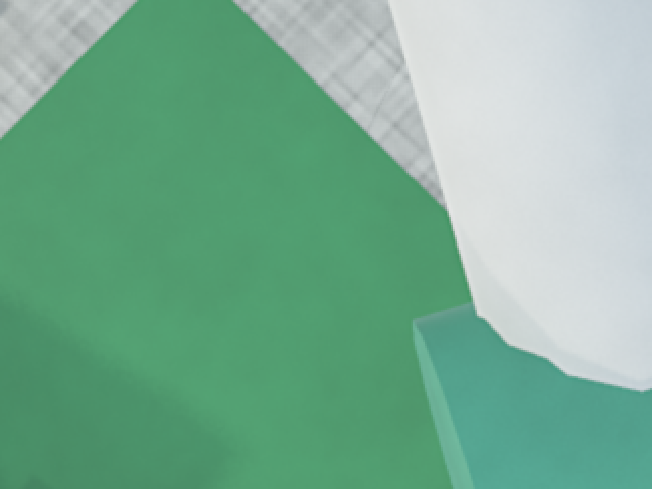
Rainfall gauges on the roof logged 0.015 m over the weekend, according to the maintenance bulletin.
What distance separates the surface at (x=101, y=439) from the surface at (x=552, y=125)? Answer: 0.645 m
